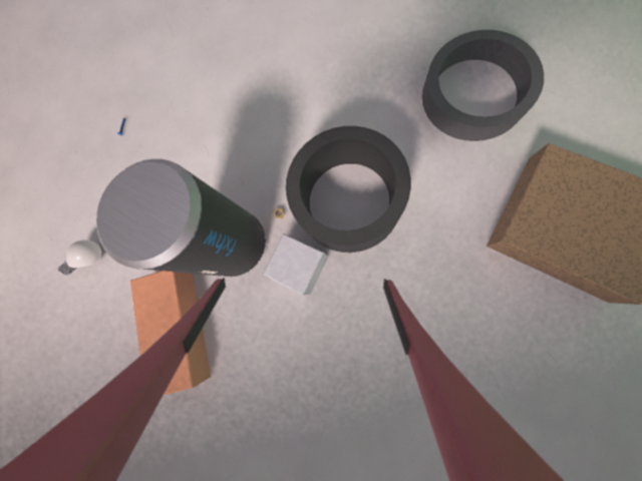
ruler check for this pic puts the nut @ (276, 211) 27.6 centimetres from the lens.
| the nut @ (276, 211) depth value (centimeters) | 27.6 |
